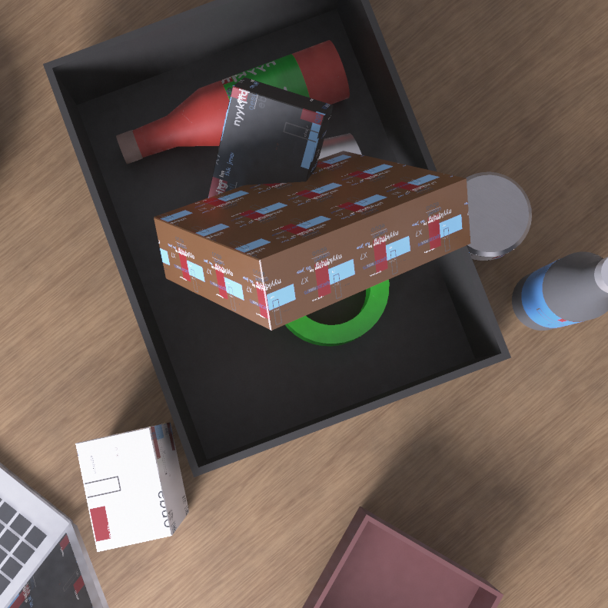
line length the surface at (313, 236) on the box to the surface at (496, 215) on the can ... 30 cm
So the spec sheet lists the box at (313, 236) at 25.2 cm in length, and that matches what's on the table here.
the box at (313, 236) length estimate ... 25.2 cm
